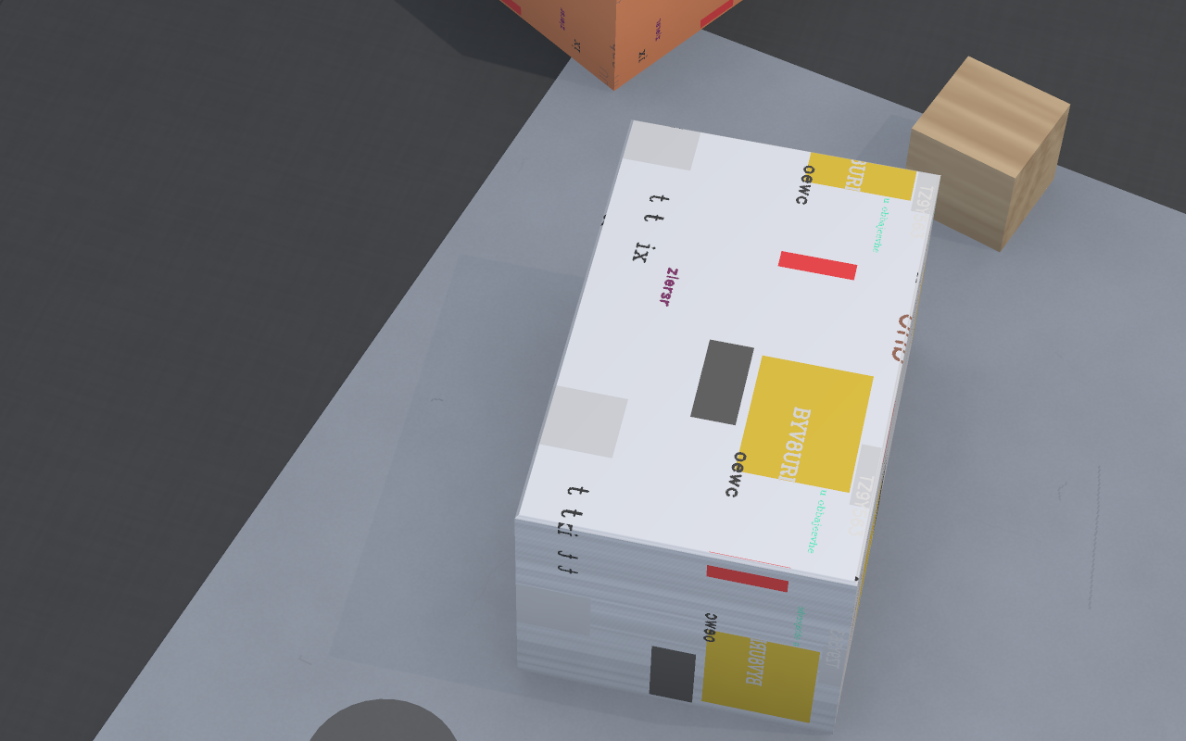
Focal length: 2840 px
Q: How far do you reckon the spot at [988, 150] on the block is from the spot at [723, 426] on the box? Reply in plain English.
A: Straight-line distance, the spot at [988, 150] on the block to the spot at [723, 426] on the box: 142 millimeters.
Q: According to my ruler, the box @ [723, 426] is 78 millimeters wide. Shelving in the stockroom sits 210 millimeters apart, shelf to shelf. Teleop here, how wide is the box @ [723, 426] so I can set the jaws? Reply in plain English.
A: Measured across, the box @ [723, 426] comes to 78 millimeters.
